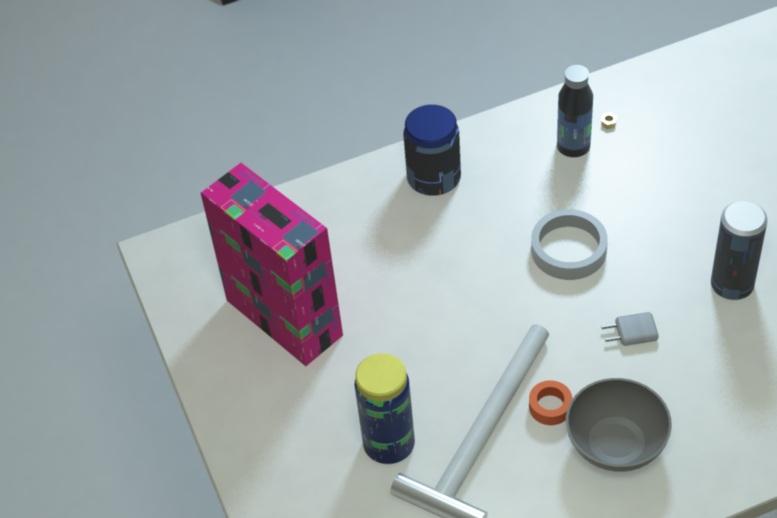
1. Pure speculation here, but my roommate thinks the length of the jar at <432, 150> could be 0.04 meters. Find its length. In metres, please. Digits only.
0.12
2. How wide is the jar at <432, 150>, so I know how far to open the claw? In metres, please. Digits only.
0.07
